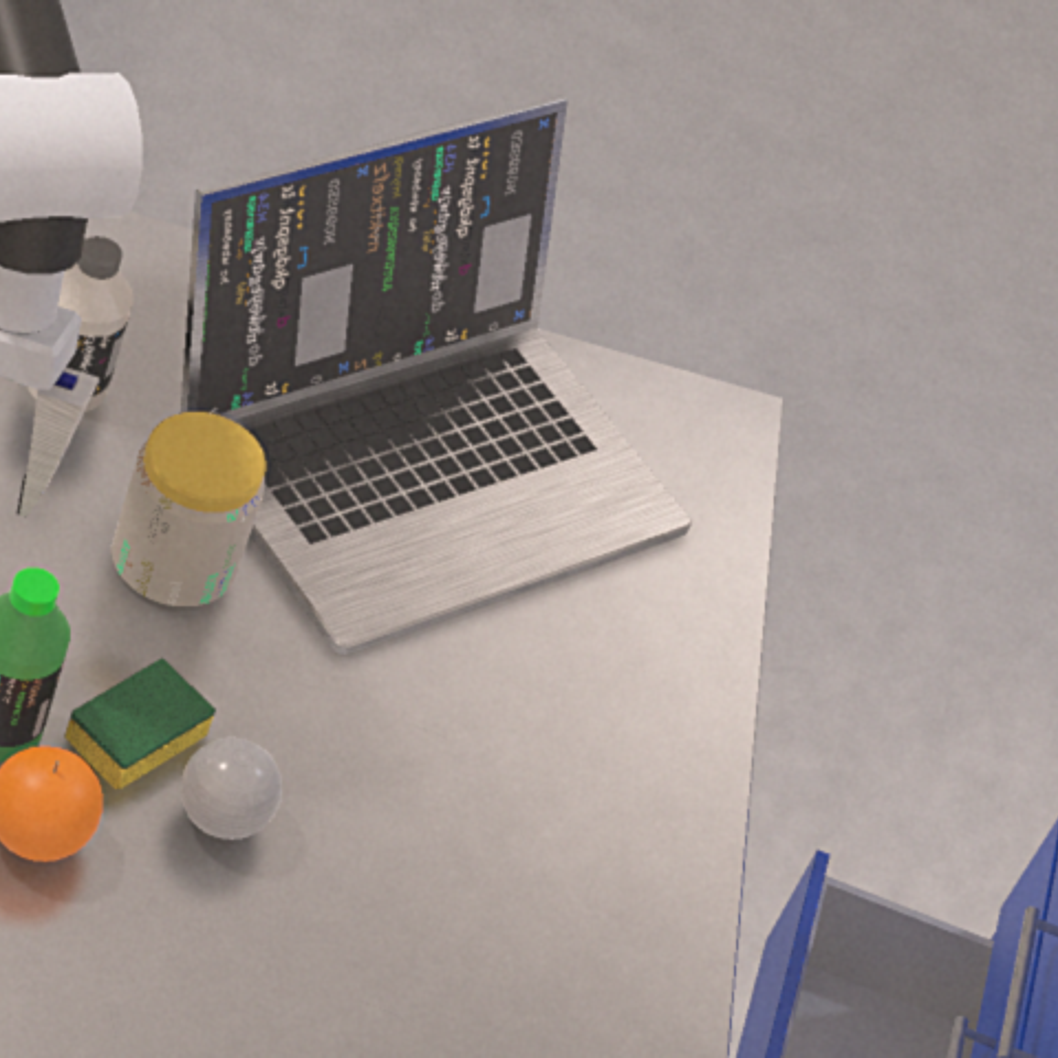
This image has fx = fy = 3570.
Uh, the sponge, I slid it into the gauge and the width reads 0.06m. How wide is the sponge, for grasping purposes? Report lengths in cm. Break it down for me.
Real size ≈ 6.0 cm (your figure)
No estimate is needed, so the answer is 6.0 cm.
